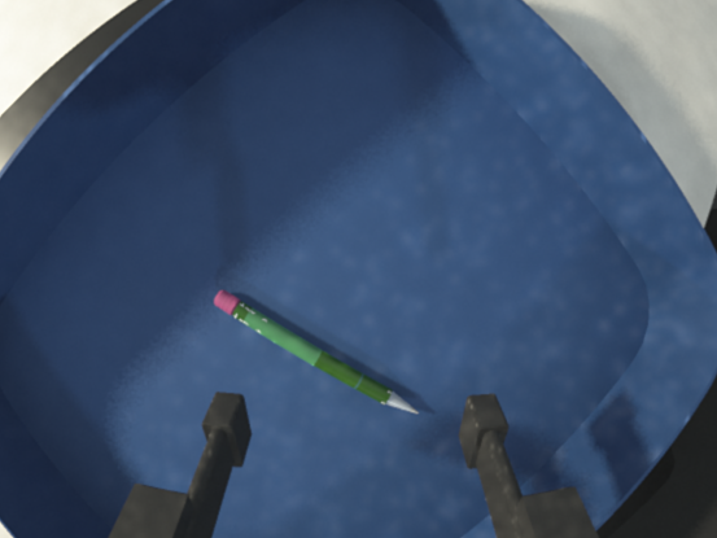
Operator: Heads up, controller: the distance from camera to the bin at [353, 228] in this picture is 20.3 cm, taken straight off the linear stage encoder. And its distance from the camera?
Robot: 20.3 cm from the camera.
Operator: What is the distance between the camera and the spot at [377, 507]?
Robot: 20.1 cm.
